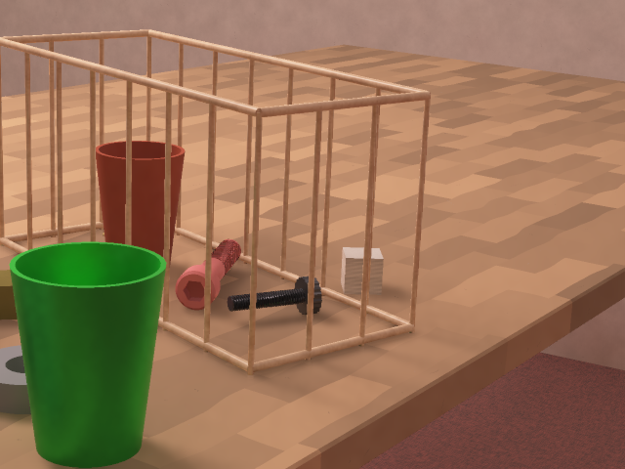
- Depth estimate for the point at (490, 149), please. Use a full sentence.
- Along the camera's viewing axis, the point at (490, 149) is 1.609 metres out.
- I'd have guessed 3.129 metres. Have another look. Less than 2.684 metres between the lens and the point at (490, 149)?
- Yep.
